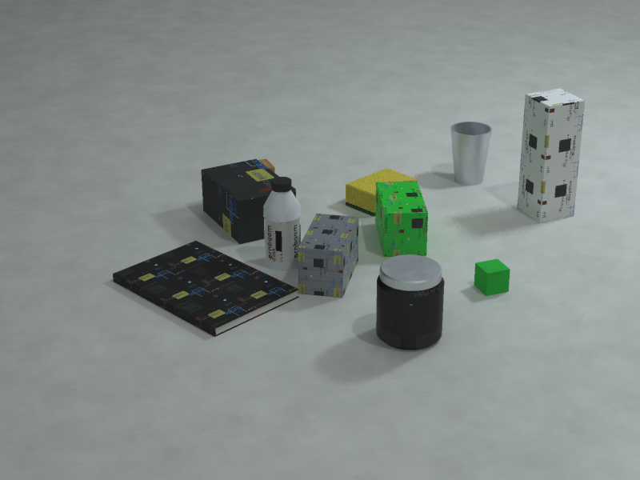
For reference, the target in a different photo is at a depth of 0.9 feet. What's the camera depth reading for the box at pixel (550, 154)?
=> Approximately 6.2 feet.
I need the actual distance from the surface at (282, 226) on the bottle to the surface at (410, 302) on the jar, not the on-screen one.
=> Approximately 1 foot.
